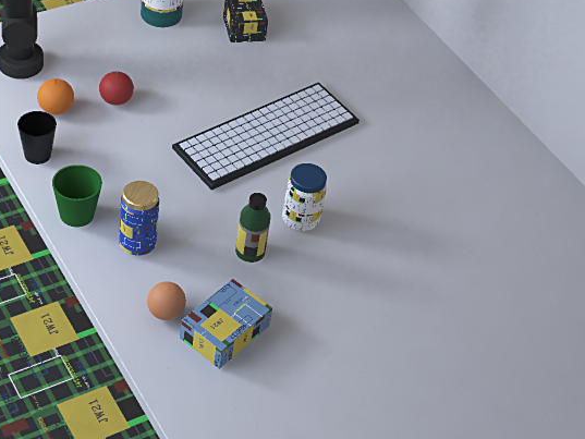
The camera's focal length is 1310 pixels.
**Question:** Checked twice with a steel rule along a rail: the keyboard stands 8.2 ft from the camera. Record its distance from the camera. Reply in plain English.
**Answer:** That's 8.2 ft.

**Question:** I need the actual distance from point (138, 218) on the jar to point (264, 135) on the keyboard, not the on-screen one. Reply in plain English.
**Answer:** It comes to 1.3 ft.

